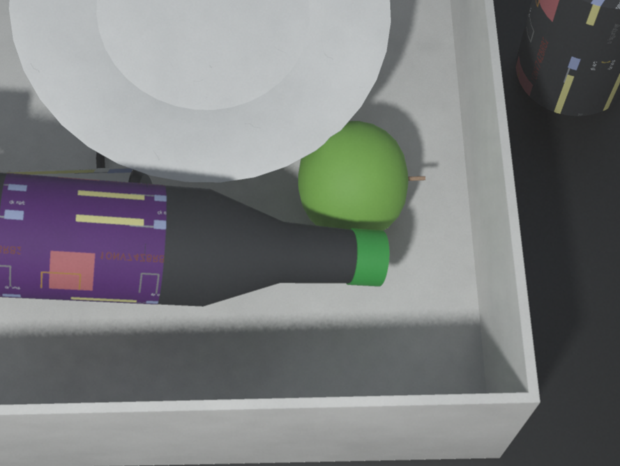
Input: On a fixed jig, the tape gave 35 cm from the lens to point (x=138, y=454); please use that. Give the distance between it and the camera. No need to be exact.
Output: 35 cm.
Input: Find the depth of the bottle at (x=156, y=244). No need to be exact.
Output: ~32 cm.
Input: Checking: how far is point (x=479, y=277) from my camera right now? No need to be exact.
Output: ~38 cm.
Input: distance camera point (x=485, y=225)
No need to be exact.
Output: ~36 cm.
